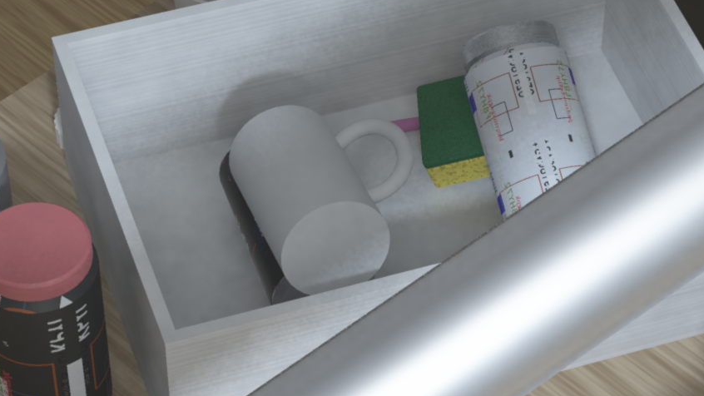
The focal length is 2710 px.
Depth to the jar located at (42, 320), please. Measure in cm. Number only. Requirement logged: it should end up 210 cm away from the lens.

153.6

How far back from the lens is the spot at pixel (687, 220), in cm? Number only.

111.3

